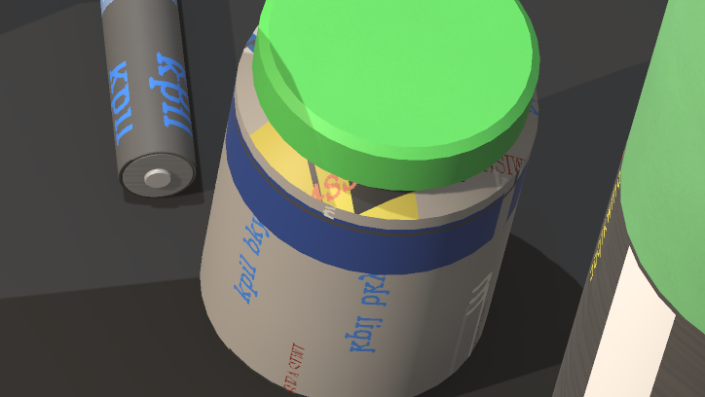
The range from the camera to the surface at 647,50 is 126 cm.
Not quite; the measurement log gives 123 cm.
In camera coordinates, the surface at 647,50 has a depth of 123 cm.
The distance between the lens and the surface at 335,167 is 109 cm.
